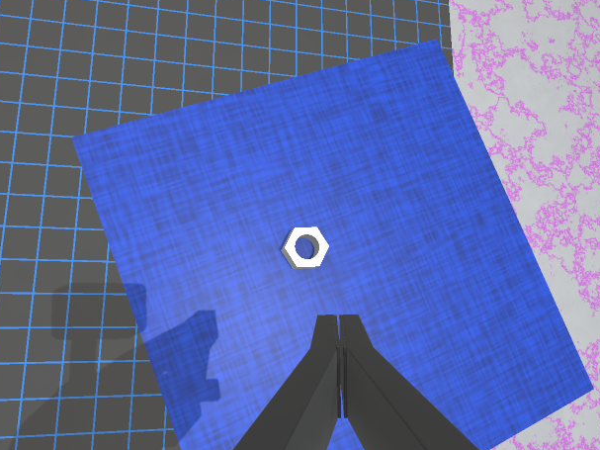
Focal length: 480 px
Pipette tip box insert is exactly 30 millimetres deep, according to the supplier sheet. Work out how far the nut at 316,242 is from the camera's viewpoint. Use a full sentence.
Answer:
The distance from the camera to the nut at 316,242 is 392 millimetres.
